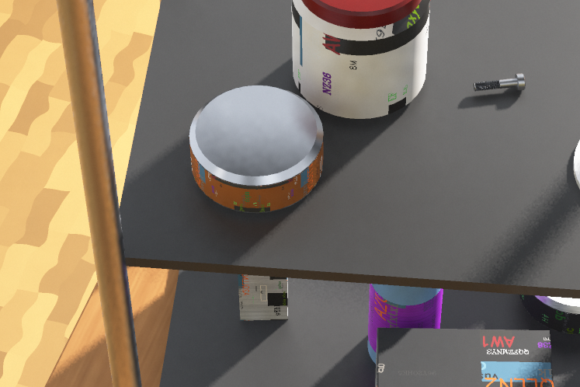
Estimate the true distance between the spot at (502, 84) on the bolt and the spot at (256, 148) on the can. 182 mm
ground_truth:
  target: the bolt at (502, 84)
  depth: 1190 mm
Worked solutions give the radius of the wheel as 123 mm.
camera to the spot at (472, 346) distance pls 1303 mm
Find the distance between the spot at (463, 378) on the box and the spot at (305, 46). 275 mm
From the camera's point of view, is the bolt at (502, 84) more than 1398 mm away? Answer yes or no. no
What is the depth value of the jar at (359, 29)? 1122 mm
